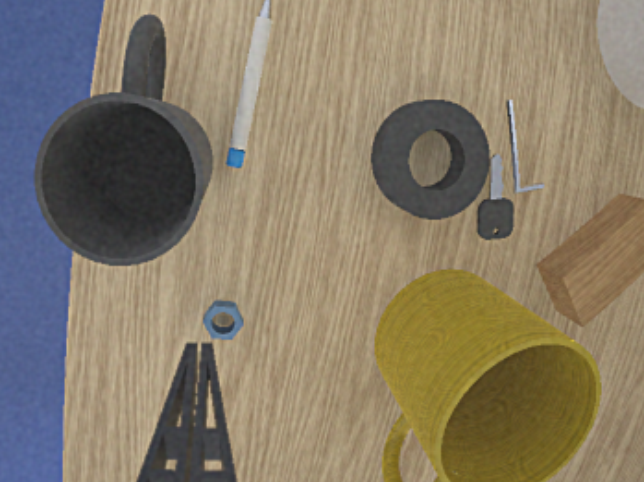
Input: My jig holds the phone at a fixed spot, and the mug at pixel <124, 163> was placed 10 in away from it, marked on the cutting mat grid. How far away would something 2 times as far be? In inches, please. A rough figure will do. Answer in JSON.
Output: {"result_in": 20}
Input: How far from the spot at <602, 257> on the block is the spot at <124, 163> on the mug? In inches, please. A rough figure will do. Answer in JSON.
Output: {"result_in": 11}
